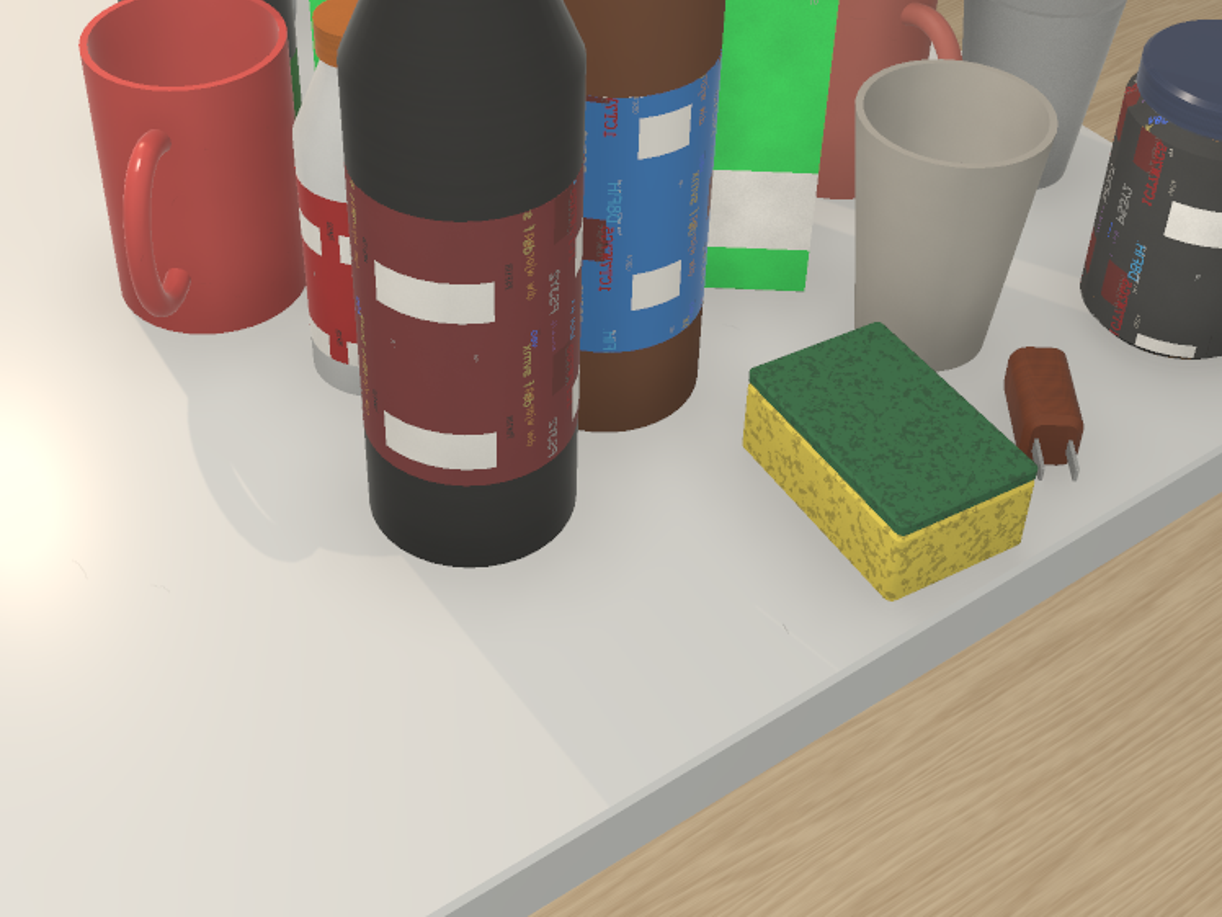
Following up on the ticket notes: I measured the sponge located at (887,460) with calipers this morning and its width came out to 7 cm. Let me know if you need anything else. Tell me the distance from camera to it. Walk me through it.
True span = 7.0 cm (from the question)
Endpoints: (813, 522), (954, 391)
Span in pixels = √((954 − 813)² + (522 − 391)²) = 192 px
Focal length ≈ 1870 px
Depth = focal length × true span / span in pixels = 1870 × 7.0 / 192 = 68.2 cm
